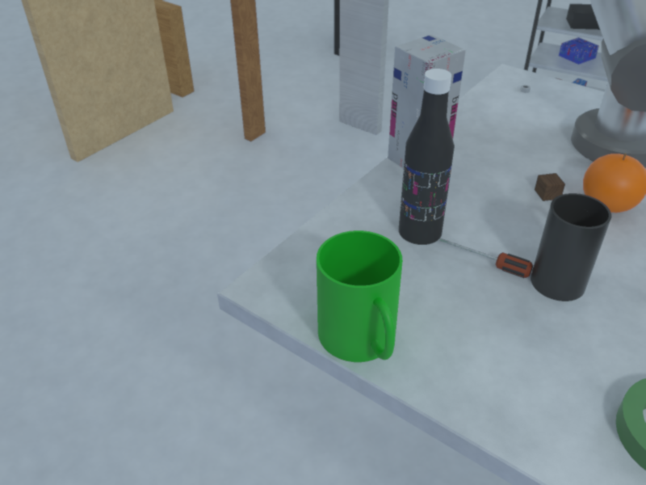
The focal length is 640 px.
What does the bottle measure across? 0.058 meters.
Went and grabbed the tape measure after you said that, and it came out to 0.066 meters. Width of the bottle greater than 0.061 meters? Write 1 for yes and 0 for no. 1
